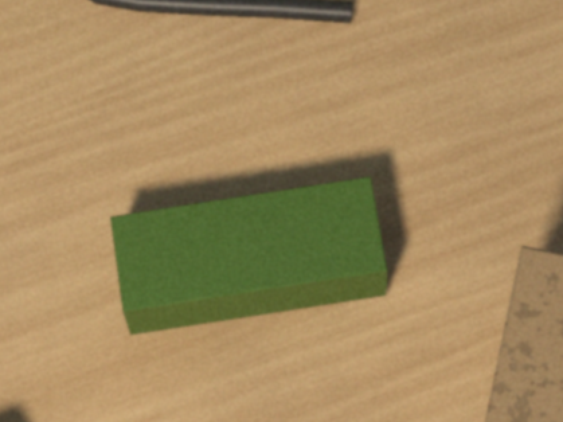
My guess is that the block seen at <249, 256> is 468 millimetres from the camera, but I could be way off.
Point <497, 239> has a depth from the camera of 600 millimetres.
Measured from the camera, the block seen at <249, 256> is 578 millimetres away.
